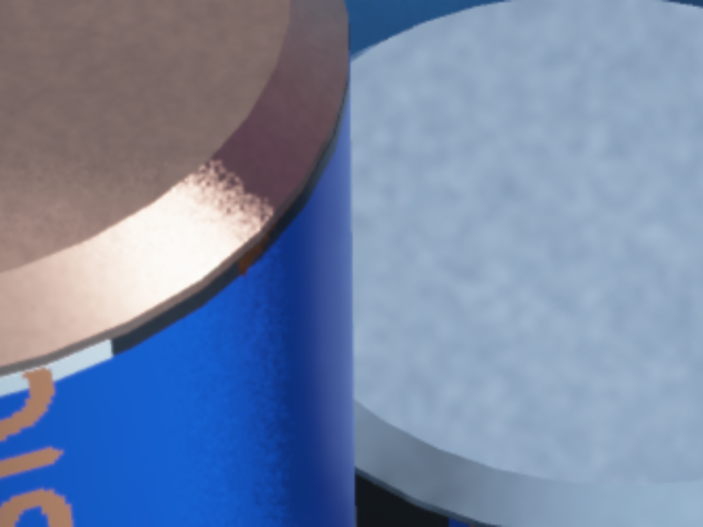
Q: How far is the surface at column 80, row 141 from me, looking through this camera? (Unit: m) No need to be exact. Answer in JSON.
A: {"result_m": 0.18}
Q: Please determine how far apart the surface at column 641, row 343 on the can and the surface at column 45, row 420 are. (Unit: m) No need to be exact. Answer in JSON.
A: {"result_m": 0.12}
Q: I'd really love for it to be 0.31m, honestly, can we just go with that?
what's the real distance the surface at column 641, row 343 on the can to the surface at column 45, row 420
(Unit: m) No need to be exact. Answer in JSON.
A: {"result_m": 0.12}
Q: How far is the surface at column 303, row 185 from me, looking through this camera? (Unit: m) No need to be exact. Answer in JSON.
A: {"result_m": 0.18}
